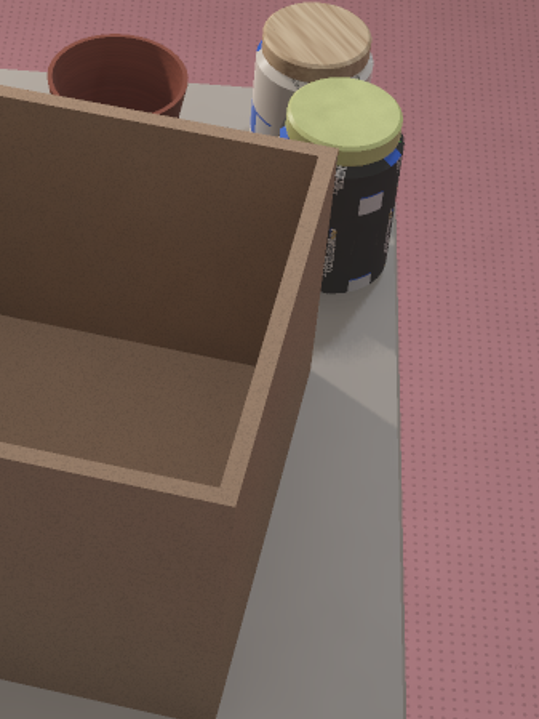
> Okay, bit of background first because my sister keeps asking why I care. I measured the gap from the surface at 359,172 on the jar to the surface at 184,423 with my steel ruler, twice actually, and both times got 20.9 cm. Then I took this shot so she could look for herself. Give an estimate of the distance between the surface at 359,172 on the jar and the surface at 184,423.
Straight line: 20.9 cm.
